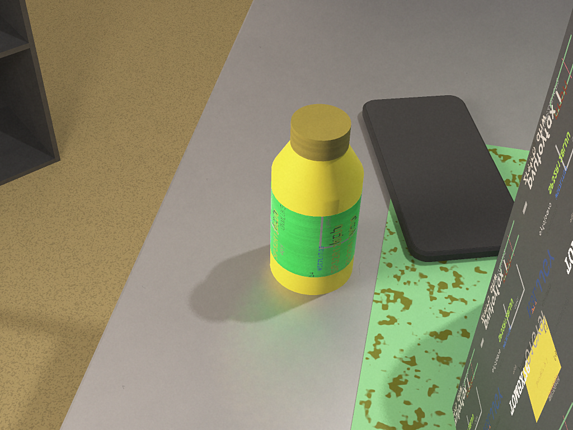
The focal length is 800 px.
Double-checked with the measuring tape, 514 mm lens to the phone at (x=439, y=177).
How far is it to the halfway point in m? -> 0.257 m.
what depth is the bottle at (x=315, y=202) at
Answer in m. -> 0.403 m.
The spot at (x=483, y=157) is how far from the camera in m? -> 0.529 m.
